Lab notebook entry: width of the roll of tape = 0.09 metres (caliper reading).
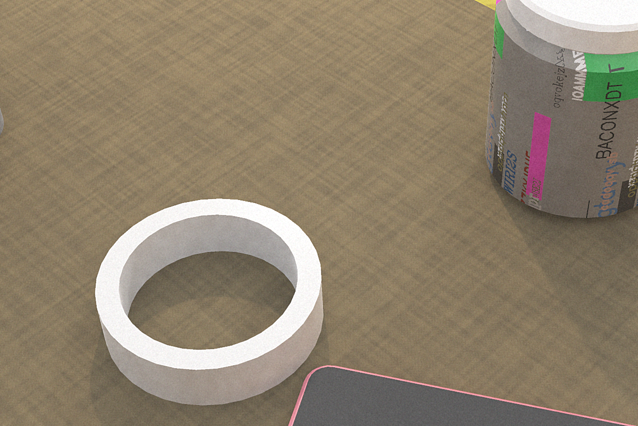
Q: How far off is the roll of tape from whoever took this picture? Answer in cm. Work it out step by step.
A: Actual size = 9.0 cm (given)
Edge pixels: (97, 309), (322, 295)
Size in pixels = sqrt((322 - 97)**2 + (309 - 295)**2) = 225 px
Focal length ~ 1260 px
Distance from the camera = focal length * actual size / size in pixels = 1260 * 9.0 / 225 = 50.4 cm
